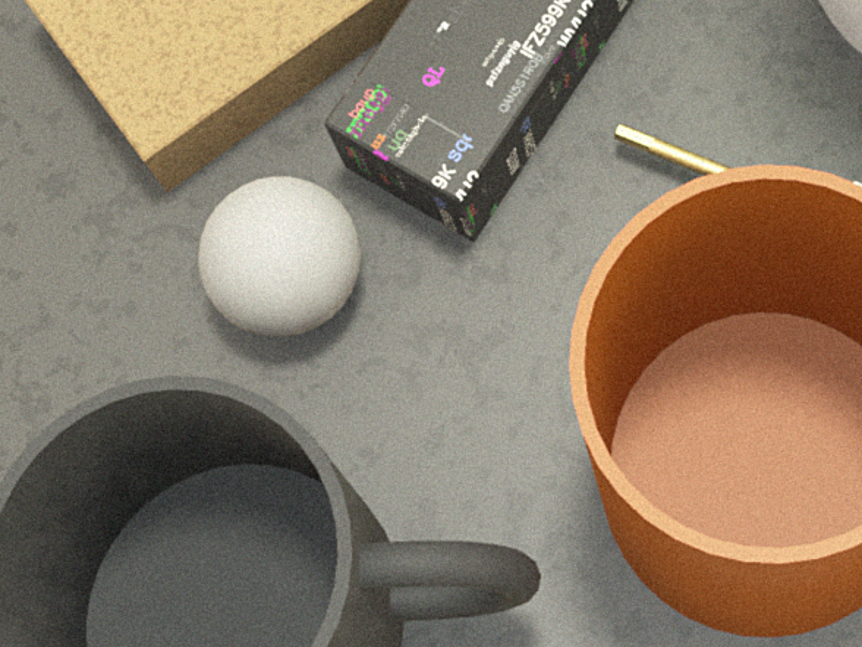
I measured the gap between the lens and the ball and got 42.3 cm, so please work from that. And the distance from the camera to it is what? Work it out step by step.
Depth ≈ 42.3 cm (given)
Answer: 42.3 cm
